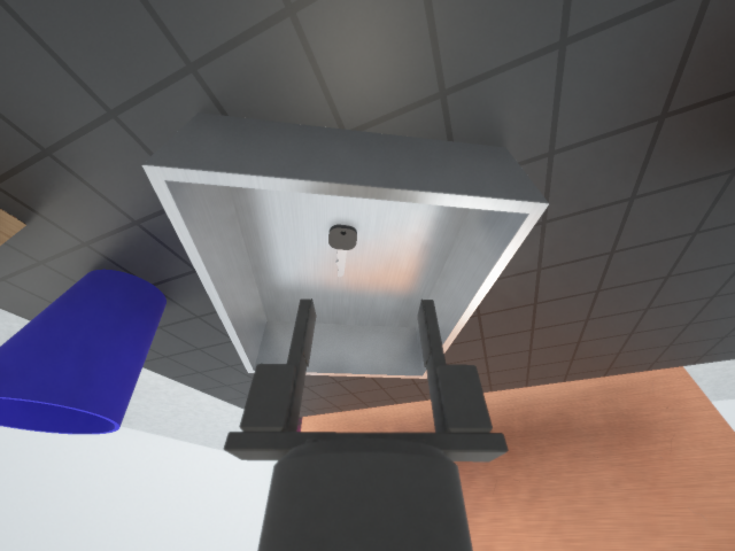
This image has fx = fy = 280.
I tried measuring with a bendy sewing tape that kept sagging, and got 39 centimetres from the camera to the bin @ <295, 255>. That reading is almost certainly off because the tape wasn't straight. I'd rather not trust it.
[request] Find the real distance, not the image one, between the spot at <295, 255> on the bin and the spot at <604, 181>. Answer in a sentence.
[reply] A straight line from the spot at <295, 255> on the bin to the spot at <604, 181> would be 21.9 centimetres long.
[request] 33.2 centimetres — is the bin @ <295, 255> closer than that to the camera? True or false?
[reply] true
